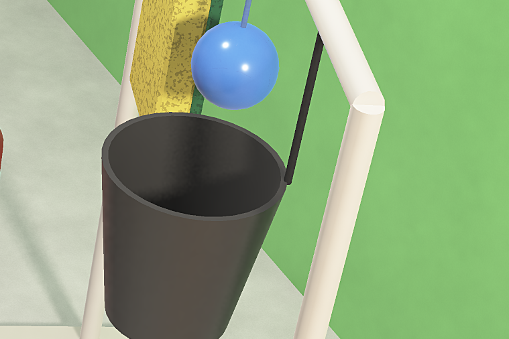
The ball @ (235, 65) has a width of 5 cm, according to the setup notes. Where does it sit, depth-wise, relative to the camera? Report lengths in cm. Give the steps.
True size: about 5.0 cm (as stated)
Endpoints: (191, 65), (278, 65)
Size in pixels = 278 - 191 = 87 px
Focal length: about 1980 px
Distance = focal length * true size / size in pixels = 1980 * 5.0 / 87 = 113.8 cm
